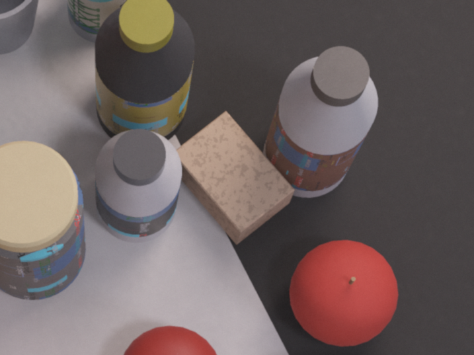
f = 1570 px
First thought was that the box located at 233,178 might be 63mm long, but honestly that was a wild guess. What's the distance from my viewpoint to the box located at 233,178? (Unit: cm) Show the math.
Physical size ≈ 6.8 cm
Endpoints: (195, 135), (267, 219)
Apparent size = √((267 - 195)² + (219 - 135)²) = 111 px
Distance = focal length · physical size / apparent size = 1570 · 6.8 / 111 = 96.2 cm
